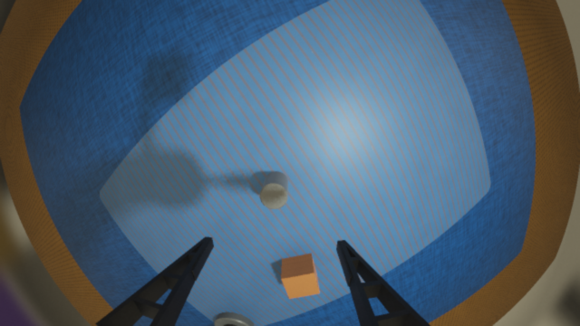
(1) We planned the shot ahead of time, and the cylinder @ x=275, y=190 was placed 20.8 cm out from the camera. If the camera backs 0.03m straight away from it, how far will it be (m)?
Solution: 0.238m
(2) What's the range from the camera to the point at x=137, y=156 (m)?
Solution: 0.248m
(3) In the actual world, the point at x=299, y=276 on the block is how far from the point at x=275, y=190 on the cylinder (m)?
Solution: 0.124m
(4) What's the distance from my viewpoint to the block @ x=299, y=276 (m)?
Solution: 0.239m
